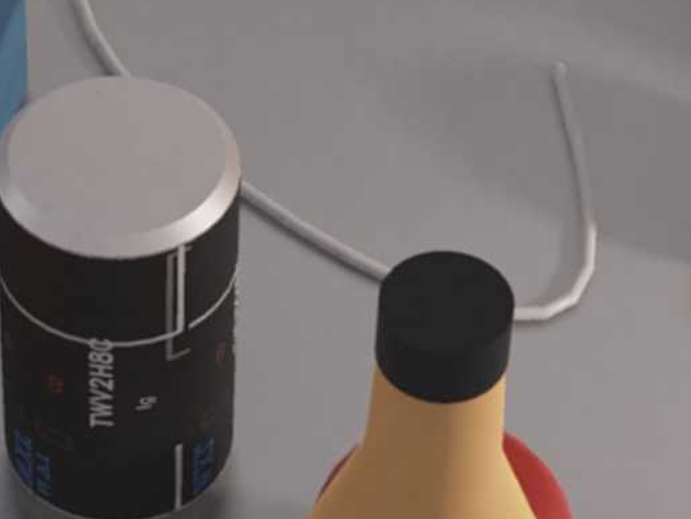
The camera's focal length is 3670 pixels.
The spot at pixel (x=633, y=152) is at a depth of 45 inches.
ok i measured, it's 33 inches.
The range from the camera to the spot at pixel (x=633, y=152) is 33 inches.
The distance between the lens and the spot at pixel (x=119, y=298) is 28 inches.
